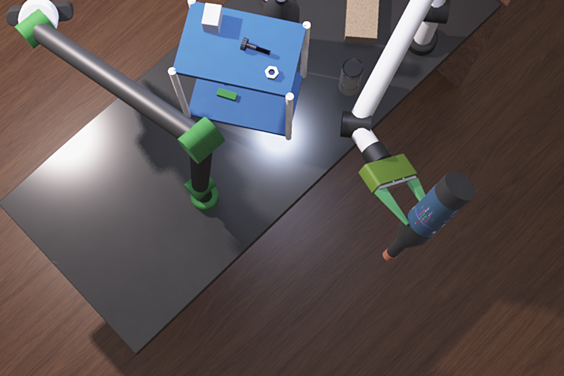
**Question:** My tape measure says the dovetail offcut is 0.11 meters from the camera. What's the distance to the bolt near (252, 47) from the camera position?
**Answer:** 1.75 meters.

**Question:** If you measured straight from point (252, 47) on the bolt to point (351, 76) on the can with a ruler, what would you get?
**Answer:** 0.3 meters.

